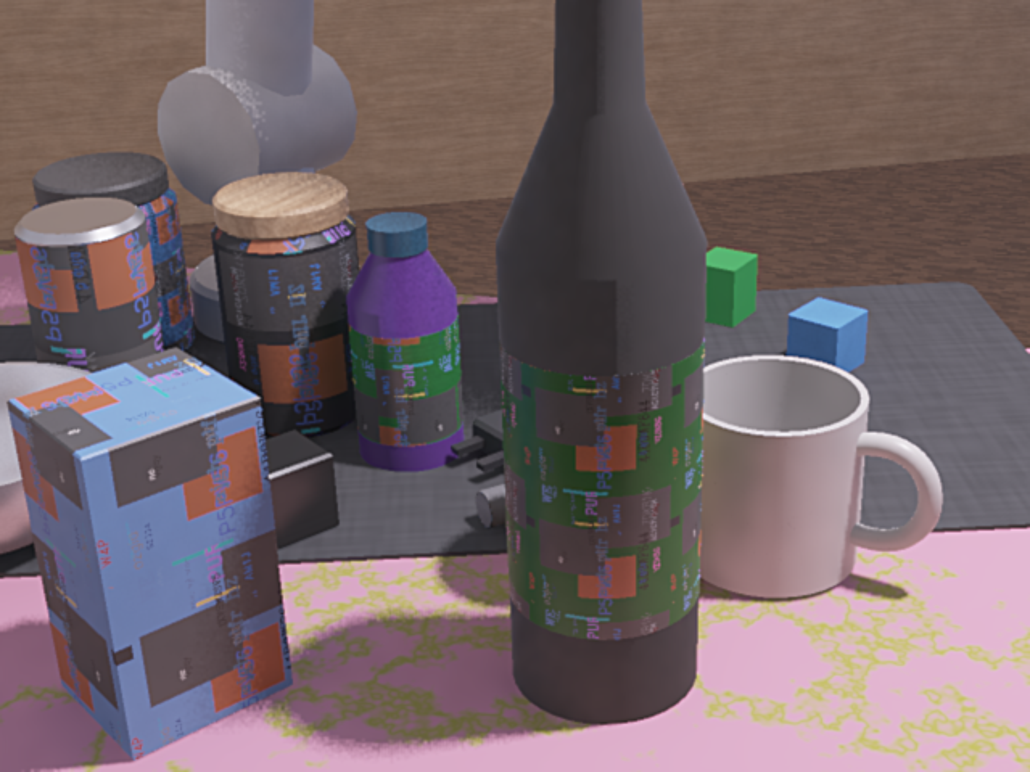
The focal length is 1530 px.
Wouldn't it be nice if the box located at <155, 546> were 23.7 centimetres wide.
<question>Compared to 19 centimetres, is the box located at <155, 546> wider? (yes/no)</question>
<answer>No.</answer>
